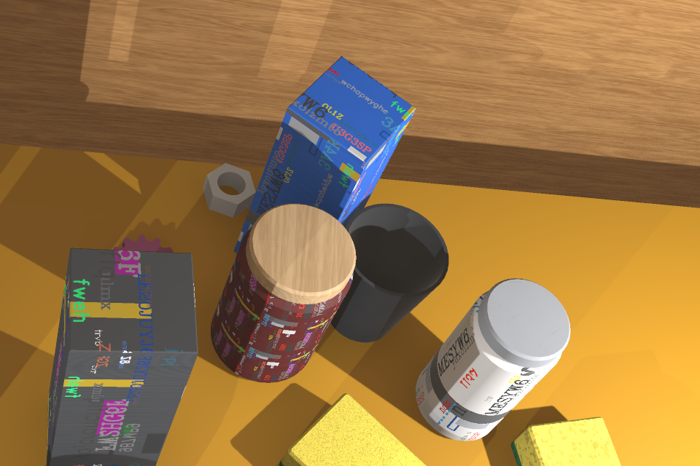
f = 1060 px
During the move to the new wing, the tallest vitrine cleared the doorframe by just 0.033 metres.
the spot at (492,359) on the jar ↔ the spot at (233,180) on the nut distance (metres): 0.3
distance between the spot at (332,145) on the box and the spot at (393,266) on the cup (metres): 0.18
